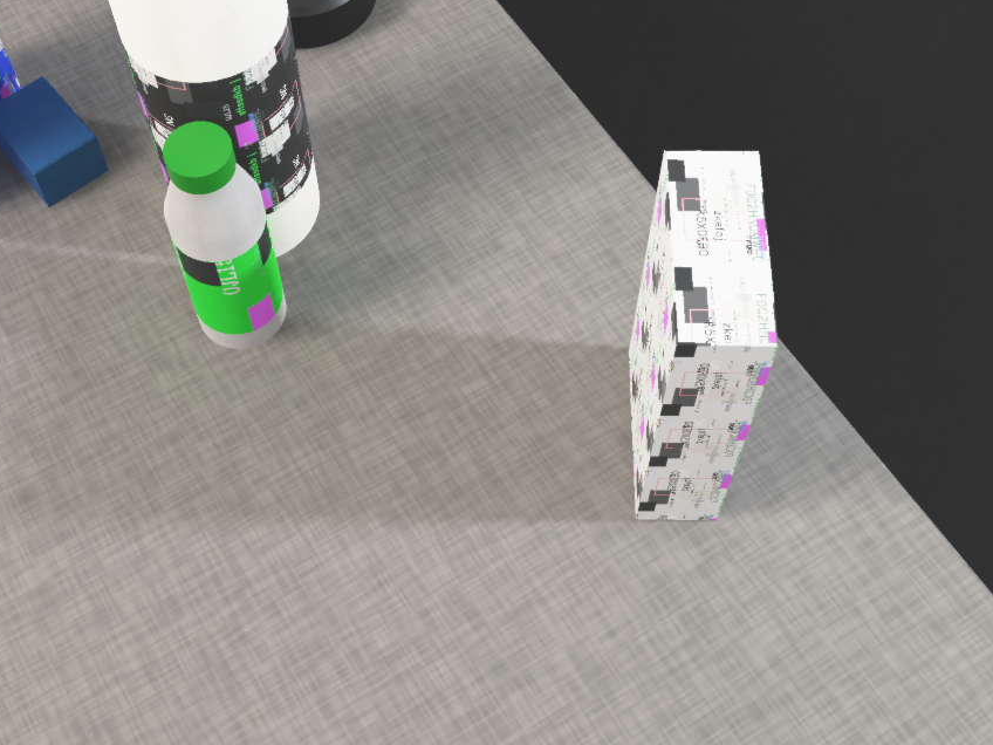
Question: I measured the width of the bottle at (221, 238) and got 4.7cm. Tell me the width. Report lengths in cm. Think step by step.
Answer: True size = 4.7 cm, as given
Answer: 4.7 cm
